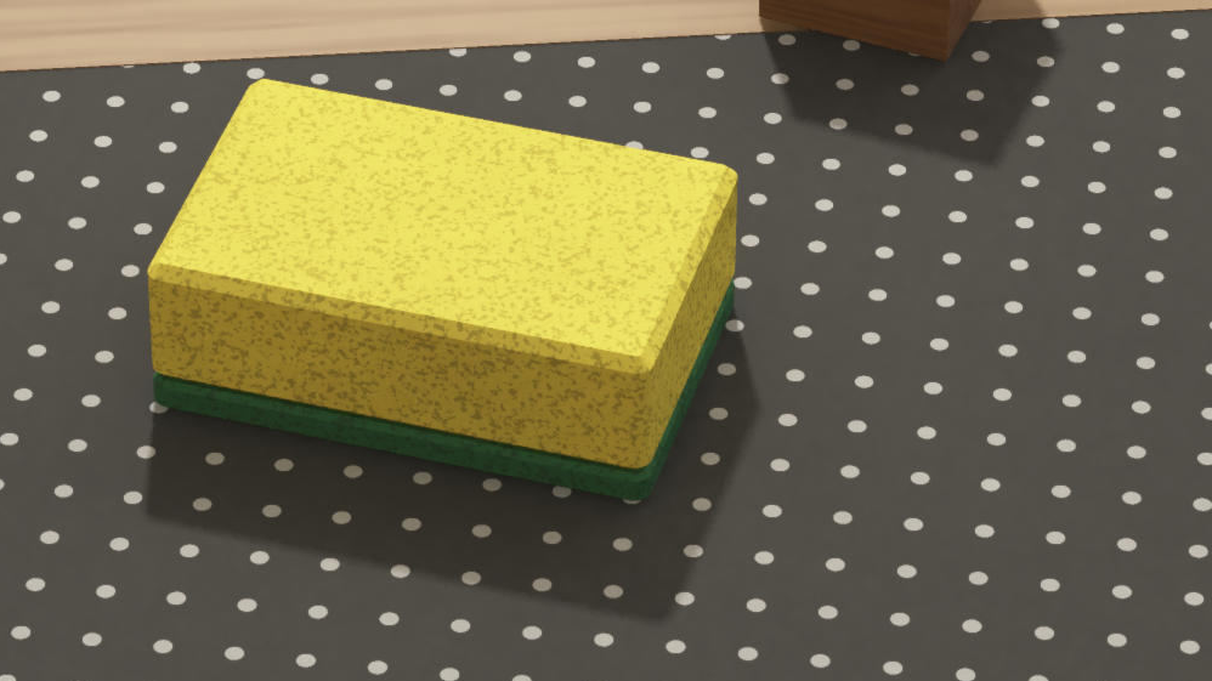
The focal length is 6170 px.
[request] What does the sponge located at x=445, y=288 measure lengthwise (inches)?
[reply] Somewhere around 3.7 inches.
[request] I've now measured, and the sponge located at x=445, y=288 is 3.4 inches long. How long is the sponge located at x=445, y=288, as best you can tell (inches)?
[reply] 3.4 inches.
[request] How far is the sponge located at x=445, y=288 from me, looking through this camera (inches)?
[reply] It's 36.3 inches away.
